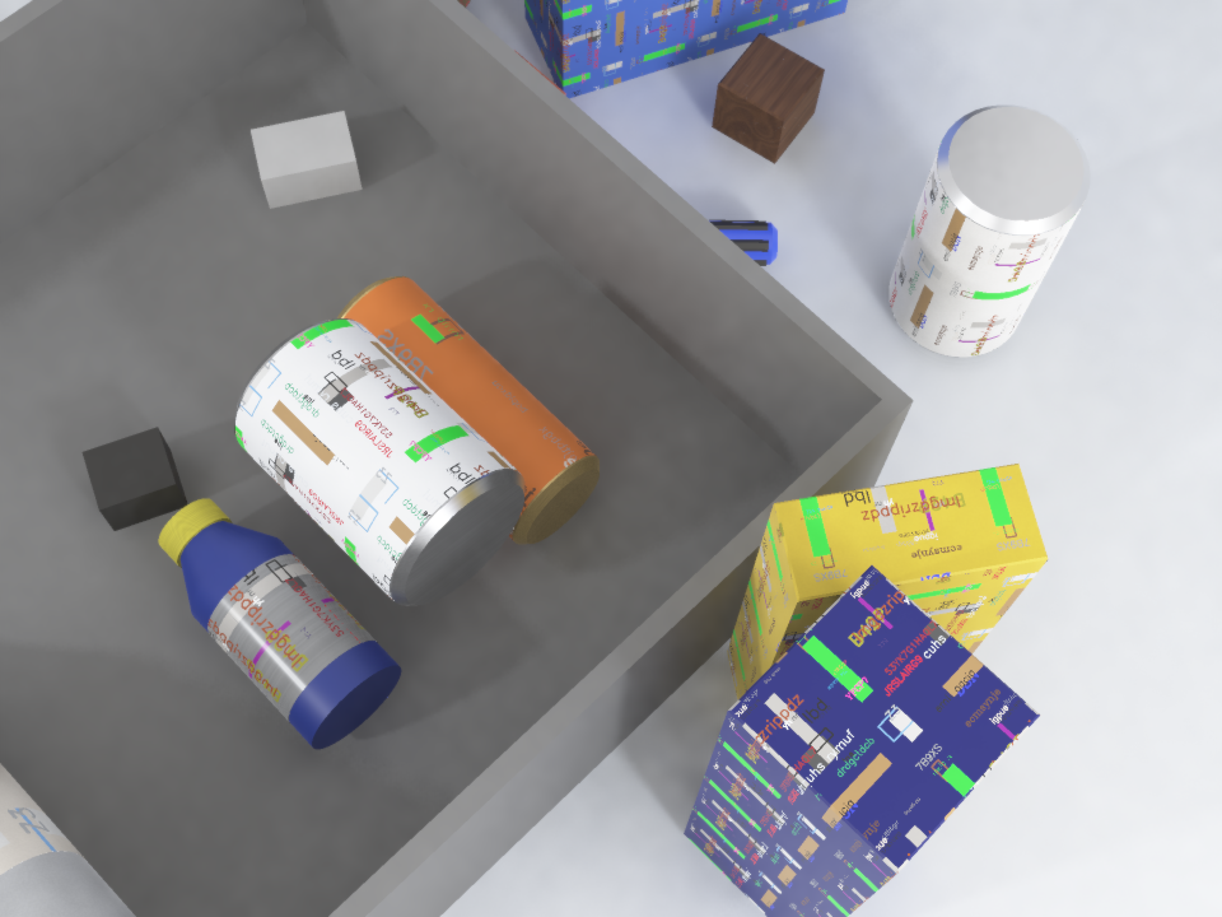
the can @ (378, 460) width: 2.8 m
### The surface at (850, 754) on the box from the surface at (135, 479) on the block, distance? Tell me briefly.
14.7 in

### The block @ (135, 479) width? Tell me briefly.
Approximately 1.5 in.

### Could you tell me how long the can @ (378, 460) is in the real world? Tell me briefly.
It comes to about 5 in.

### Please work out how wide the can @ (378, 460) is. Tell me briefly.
I think there's been a mix-up: it looks like 2.8 in, not 2.8 m.

